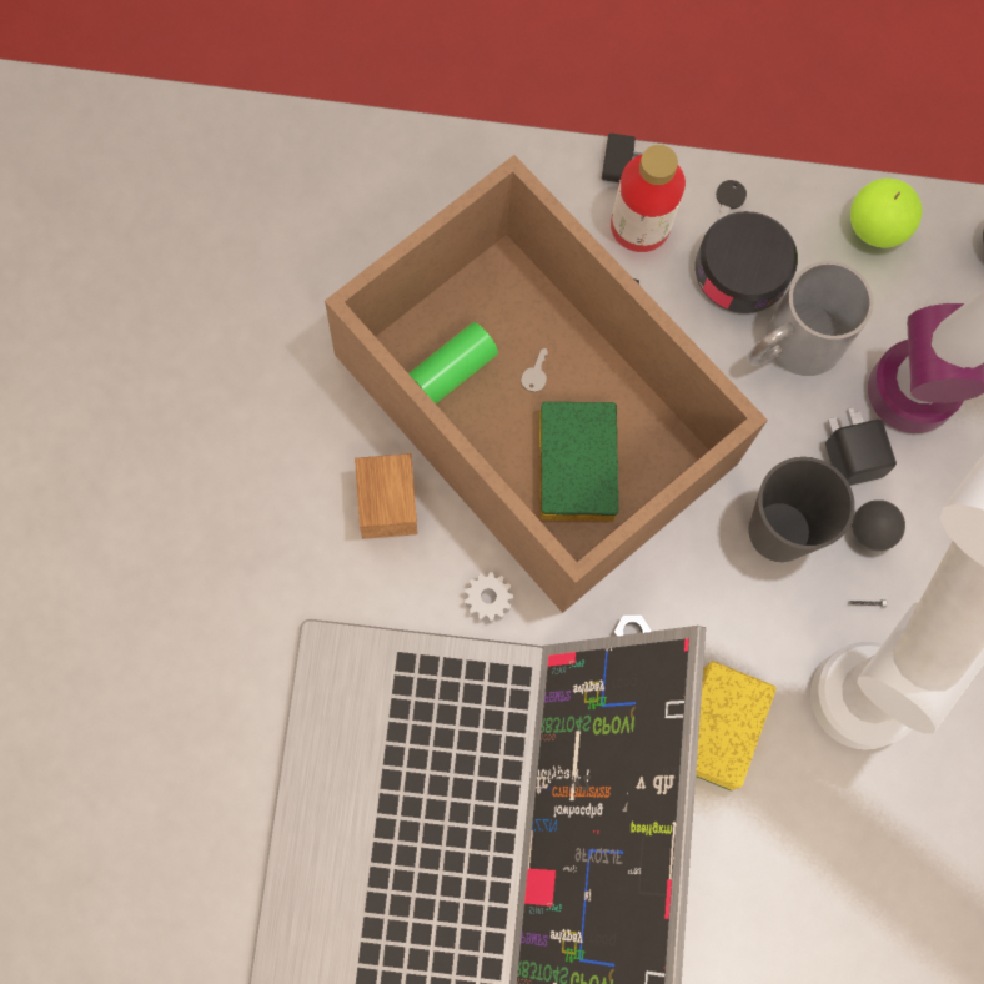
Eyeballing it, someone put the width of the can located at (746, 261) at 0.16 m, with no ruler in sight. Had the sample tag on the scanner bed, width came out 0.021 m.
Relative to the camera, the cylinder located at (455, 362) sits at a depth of 1.24 m.
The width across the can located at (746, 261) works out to 0.08 m.
